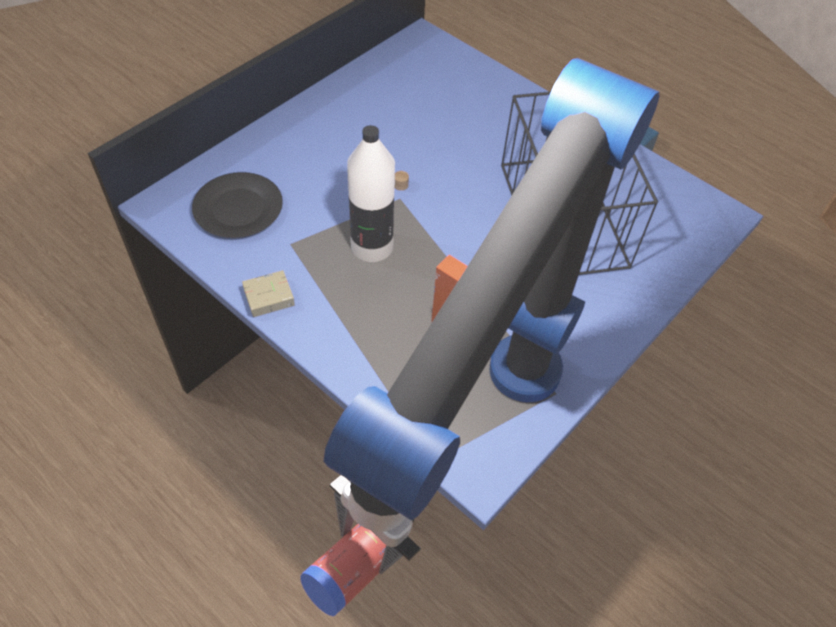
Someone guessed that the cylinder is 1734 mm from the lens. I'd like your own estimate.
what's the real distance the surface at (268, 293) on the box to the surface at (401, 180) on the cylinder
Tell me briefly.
Roughly 403 mm.
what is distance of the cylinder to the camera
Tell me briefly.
I'd estimate 1722 mm.
